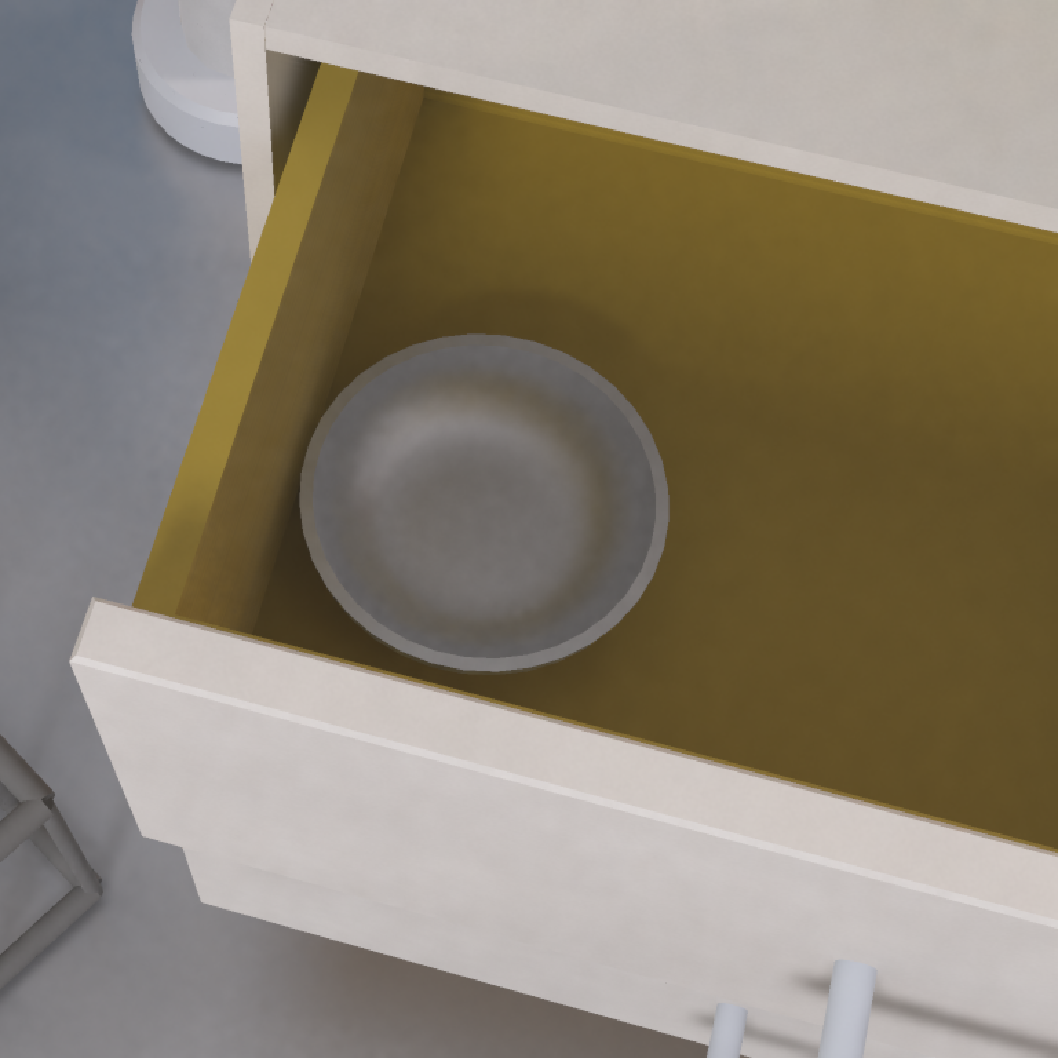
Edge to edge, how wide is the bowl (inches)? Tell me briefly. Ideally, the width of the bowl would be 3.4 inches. I'd put it at 3.3 inches.
